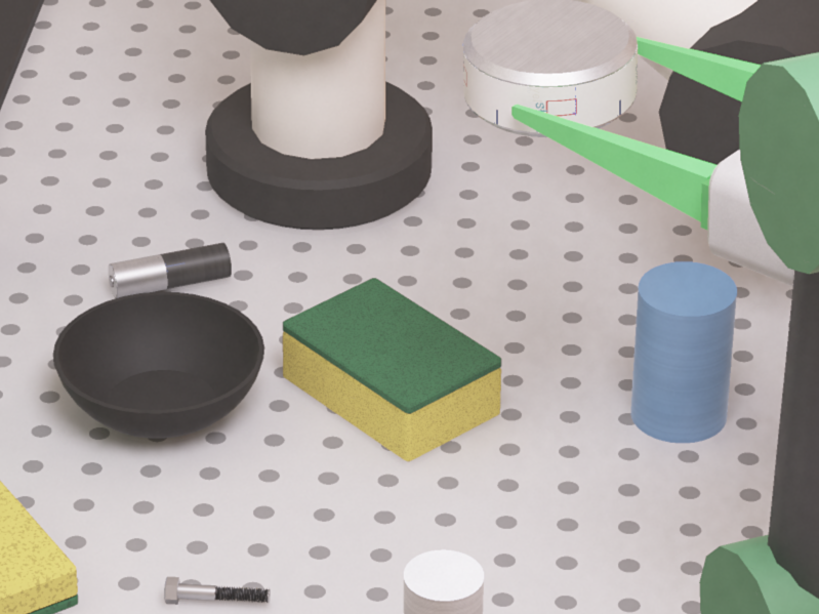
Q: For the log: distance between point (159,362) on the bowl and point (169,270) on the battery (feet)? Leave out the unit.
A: 0.3
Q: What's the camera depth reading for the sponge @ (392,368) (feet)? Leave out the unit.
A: 5.9
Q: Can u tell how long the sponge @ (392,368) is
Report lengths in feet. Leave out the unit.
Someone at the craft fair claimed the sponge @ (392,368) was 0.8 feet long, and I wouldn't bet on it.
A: 0.4
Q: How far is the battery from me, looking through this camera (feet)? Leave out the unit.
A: 6.3
